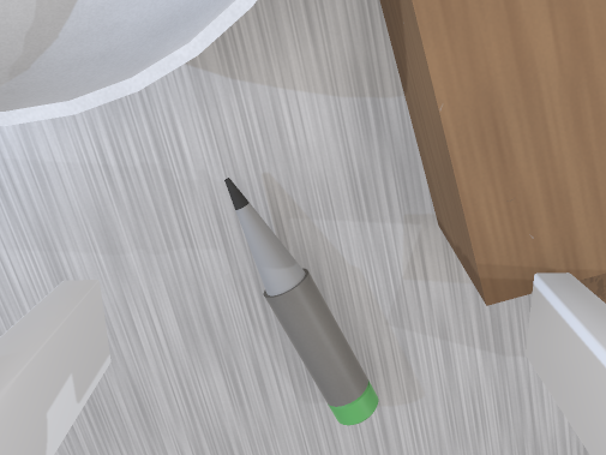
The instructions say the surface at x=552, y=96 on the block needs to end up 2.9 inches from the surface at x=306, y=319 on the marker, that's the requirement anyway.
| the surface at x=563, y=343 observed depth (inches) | 4.7 |
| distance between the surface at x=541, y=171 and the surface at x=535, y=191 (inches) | 0.2 |
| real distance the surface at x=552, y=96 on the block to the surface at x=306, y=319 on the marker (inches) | 4.1 |
